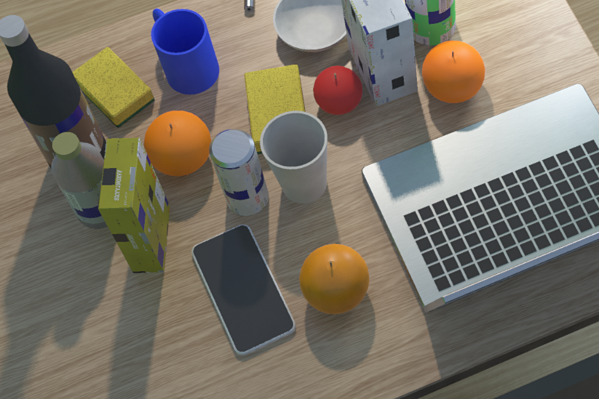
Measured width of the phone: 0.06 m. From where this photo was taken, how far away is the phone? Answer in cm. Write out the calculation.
Actual size = 6.0 cm, as given
Opposite edges: (214, 303), (272, 275)
Apparent size = √((272 - 214)² + (303 - 275)²) = 64 px
Focal length ≈ 1360 px
Depth = focal length · actual size / apparent size = 1360 · 6.0 / 64 = 127.5 cm
